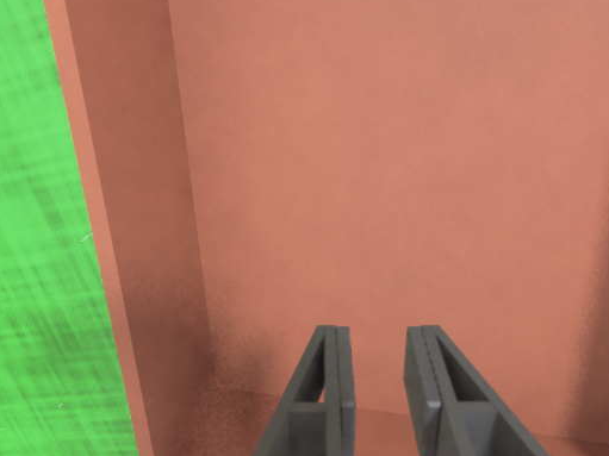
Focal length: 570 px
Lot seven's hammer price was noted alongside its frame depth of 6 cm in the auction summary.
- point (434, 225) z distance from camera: 19 cm.
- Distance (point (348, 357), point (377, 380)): 14 cm.
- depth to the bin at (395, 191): 19 cm.
